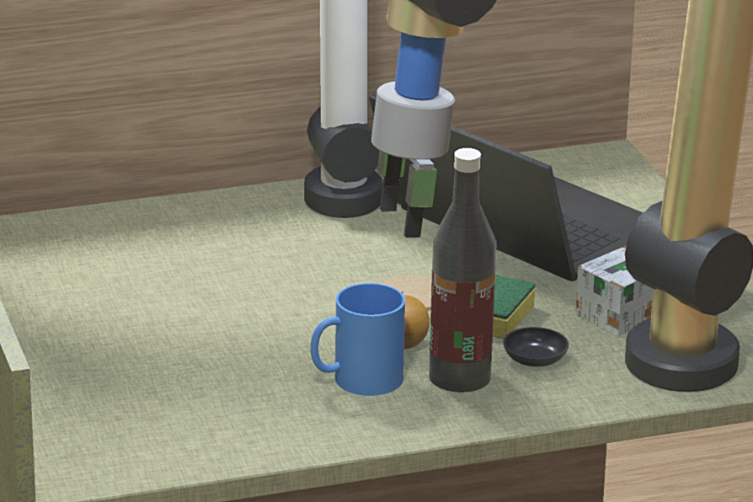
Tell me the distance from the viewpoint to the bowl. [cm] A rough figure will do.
368 centimeters

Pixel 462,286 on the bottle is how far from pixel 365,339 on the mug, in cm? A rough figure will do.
13 centimeters

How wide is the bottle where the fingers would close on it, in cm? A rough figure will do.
7 centimeters

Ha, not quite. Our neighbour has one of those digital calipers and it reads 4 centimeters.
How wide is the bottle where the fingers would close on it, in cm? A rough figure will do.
4 centimeters

